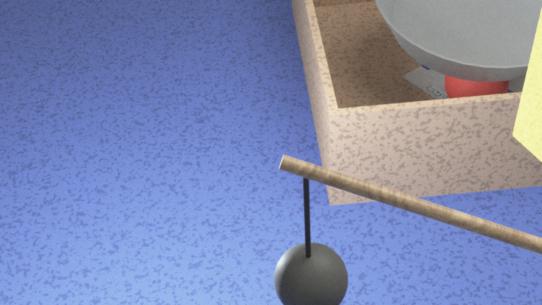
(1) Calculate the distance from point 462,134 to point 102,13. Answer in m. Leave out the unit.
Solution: 0.598
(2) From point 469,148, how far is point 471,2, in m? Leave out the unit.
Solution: 0.229
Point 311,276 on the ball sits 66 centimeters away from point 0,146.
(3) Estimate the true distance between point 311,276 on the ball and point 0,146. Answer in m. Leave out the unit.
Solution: 0.66
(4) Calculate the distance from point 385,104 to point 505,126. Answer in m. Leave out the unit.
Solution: 0.12
